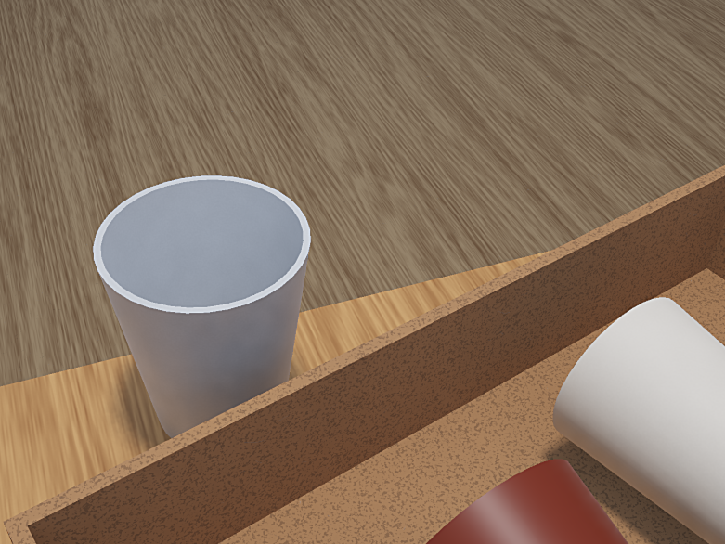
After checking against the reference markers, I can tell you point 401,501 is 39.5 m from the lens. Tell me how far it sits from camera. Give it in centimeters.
39.5 m can't be right. It looks like about 39.5 cm.
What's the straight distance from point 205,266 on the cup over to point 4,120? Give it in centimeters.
Somewhere around 181.7 cm.
